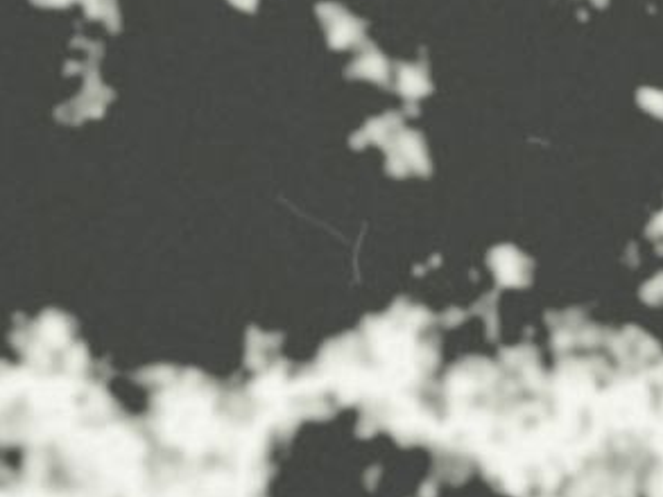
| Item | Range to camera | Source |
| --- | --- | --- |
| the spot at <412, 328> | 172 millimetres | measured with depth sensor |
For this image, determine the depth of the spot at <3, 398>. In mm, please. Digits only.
162

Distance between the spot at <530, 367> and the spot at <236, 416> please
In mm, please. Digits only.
40

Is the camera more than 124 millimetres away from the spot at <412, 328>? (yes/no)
Yes.

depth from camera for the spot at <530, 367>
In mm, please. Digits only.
174

